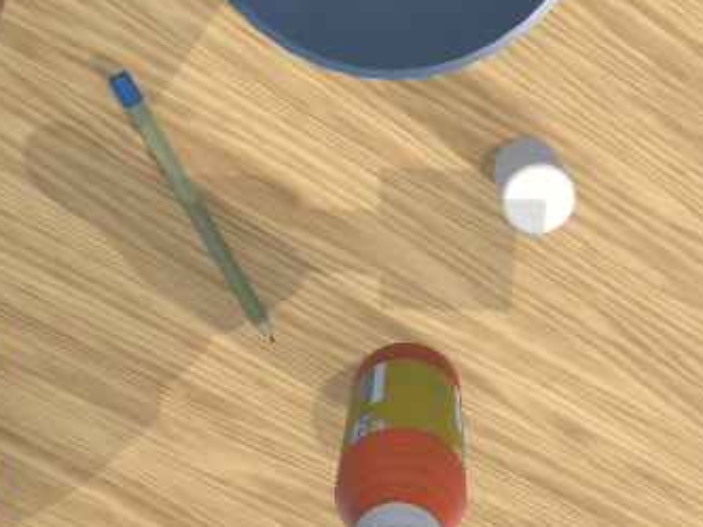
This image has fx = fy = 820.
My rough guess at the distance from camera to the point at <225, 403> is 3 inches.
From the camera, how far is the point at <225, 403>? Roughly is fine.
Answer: 15 inches
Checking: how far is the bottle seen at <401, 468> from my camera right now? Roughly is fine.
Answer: 11 inches
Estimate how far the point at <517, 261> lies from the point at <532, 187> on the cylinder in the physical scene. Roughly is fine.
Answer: 2 inches
